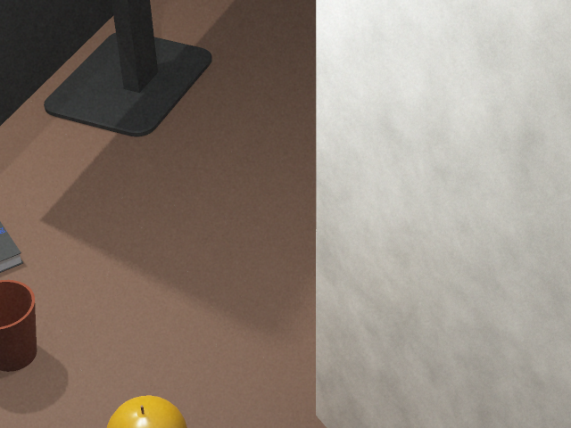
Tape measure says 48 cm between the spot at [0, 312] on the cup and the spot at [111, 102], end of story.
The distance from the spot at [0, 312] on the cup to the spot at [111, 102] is 48 cm.
